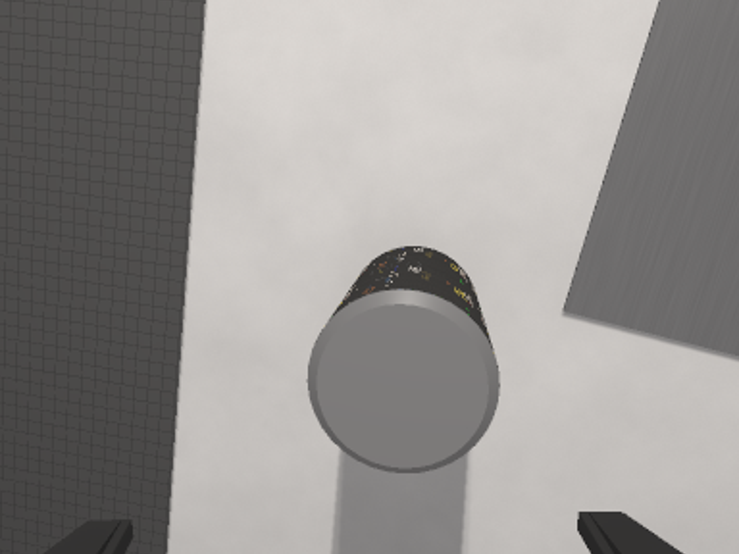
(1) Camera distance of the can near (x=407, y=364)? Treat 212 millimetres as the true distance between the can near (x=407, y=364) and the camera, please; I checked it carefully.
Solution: Along the camera's viewing axis, the can near (x=407, y=364) is 212 millimetres out.
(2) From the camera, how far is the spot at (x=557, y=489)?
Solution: The spot at (x=557, y=489) has a depth from the camera of 343 millimetres.
